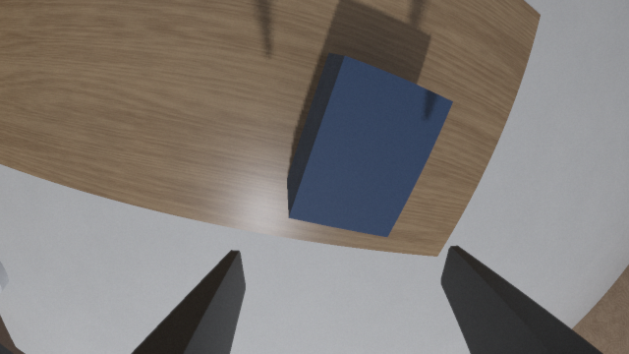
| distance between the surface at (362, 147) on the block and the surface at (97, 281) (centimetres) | 25.9 |
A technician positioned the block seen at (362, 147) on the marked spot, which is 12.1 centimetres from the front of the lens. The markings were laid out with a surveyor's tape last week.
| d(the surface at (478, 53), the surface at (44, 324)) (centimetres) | 57.2 |
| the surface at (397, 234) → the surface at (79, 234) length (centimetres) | 25.5 |
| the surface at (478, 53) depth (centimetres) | 14.4 |
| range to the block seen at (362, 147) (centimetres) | 12.1 |
